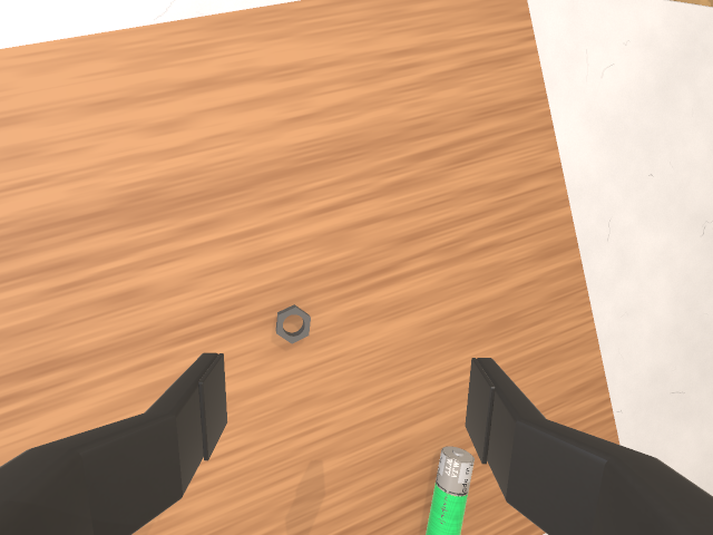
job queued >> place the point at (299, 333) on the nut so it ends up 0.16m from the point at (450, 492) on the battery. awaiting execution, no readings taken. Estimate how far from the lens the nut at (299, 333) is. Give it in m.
Roughly 0.2m.
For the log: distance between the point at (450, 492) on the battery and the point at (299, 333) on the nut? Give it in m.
Roughly 0.12m.
